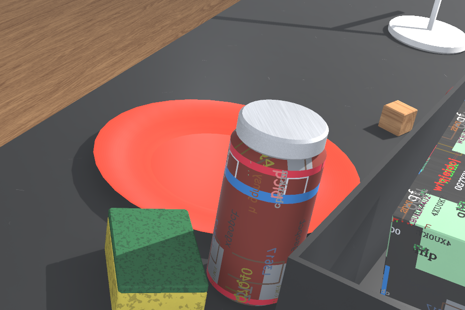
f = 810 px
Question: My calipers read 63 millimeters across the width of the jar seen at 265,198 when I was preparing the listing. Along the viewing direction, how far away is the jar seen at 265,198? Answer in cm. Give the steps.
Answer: Actual size = 6.3 cm (given)
Edges: (220, 191), (311, 214)
Apparent size = sqrt((311 - 220)**2 + (214 - 191)**2) = 94 px
Depth = focal length * actual size / apparent size = 810 * 6.3 / 94 = 54.3 cm
